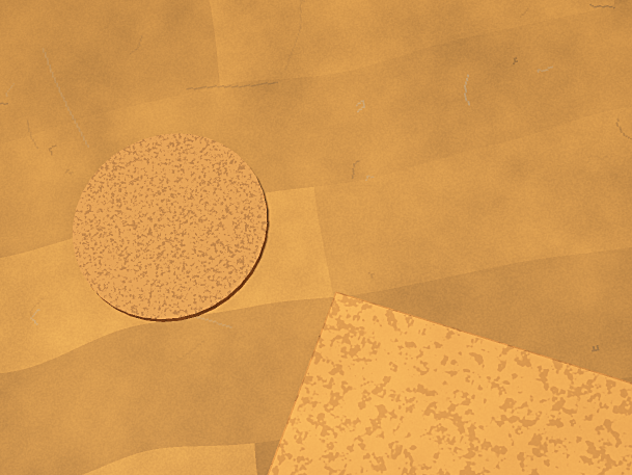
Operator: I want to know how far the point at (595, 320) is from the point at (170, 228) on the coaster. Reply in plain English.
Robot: About 18.1 centimetres.
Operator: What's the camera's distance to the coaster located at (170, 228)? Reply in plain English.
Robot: It's about 60.3 centimetres away.
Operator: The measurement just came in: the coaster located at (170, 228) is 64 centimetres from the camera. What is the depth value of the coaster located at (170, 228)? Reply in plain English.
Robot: The camera is 64 centimetres from the coaster located at (170, 228).
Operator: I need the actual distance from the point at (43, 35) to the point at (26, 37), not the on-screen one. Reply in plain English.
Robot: Straight line: 0.8 centimetres.
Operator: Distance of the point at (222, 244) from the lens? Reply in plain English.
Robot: The camera is 63.4 centimetres from the point at (222, 244).
